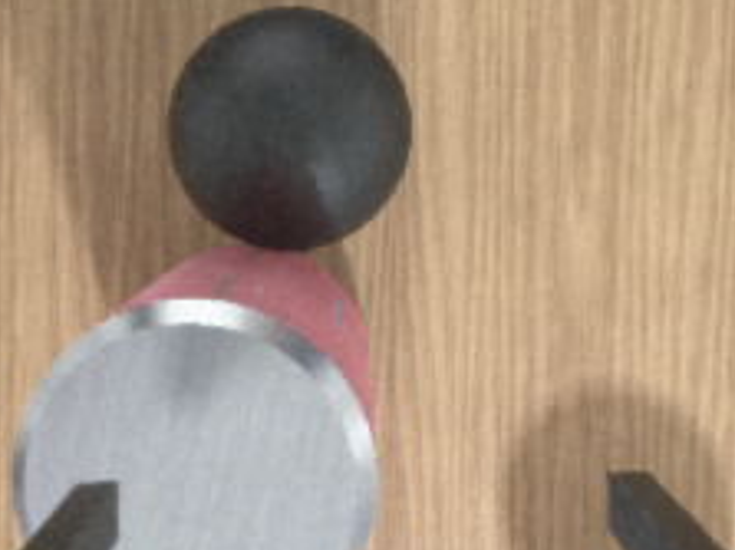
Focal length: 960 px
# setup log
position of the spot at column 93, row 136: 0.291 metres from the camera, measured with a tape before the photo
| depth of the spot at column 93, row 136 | 0.291 metres |
